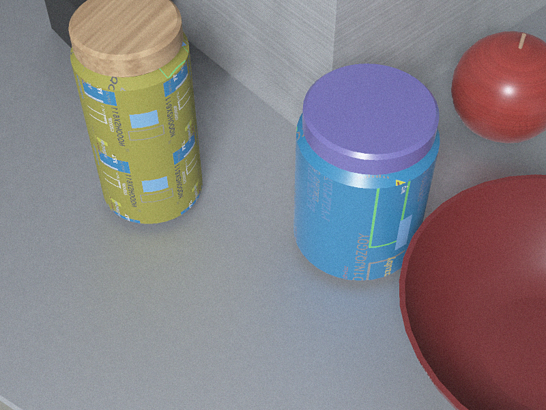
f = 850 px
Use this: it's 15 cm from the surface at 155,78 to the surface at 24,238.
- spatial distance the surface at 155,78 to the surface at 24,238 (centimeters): 15
